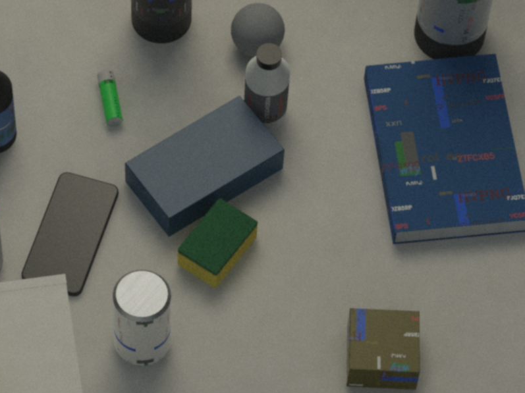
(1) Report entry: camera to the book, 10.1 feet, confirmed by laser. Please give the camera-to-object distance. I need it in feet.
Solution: 10.1 feet
